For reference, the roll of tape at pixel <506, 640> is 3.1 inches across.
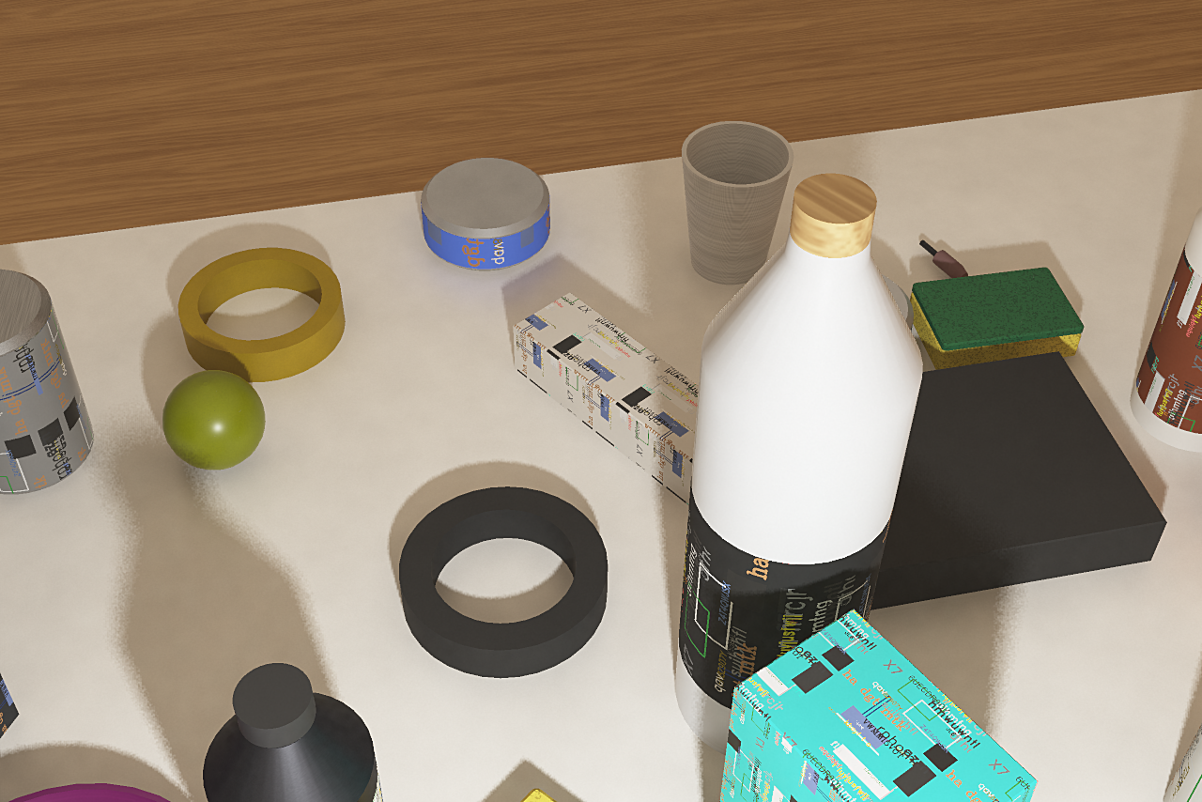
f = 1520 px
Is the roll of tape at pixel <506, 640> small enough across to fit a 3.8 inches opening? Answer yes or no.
yes

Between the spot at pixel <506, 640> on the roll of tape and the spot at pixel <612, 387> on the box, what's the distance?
approximately 5.1 inches

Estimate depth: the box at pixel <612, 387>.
approximately 25.3 inches

